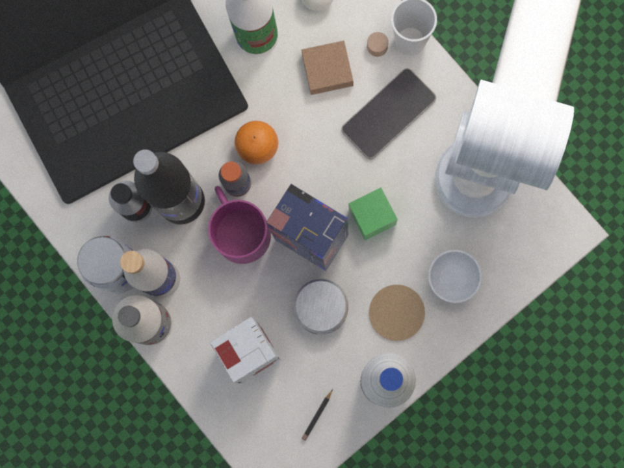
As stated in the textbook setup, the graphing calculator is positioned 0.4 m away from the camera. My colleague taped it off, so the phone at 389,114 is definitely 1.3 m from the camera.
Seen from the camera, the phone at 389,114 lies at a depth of 1.3 m.
